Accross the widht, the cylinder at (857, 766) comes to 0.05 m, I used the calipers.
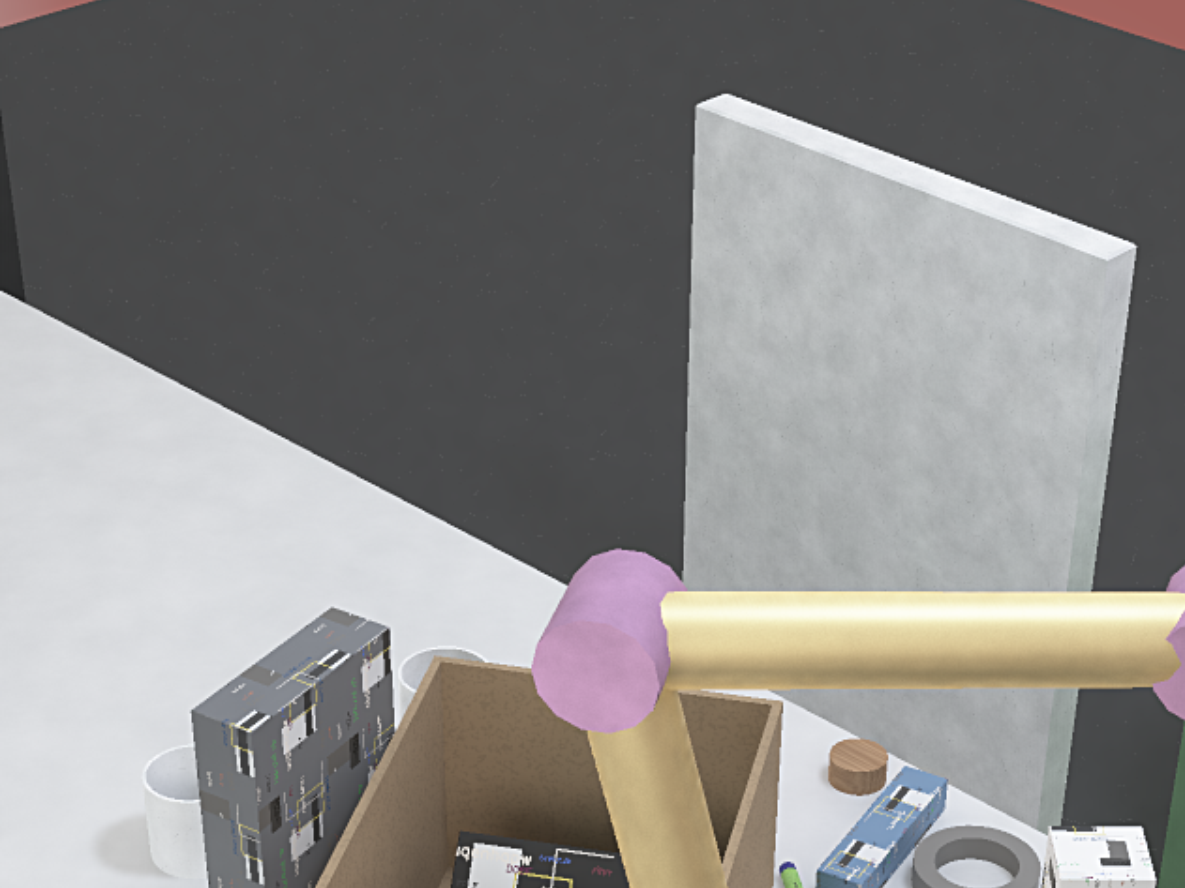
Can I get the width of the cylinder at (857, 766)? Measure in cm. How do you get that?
Actual size = 5.0 cm (given)
No estimate is needed, so the answer is 5.0 cm.
